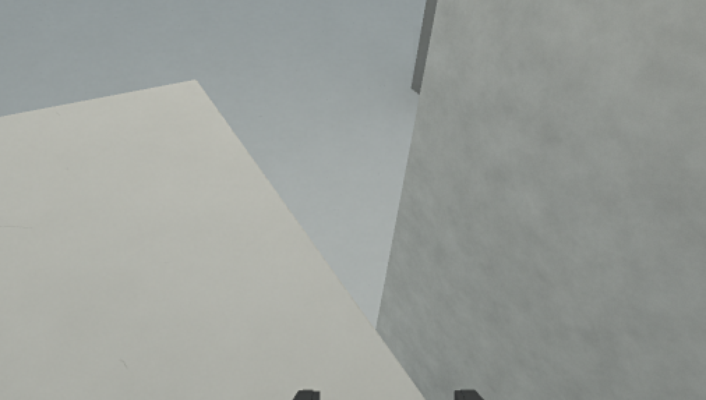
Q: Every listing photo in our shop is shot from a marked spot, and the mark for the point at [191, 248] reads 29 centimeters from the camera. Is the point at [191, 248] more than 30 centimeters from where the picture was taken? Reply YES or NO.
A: NO
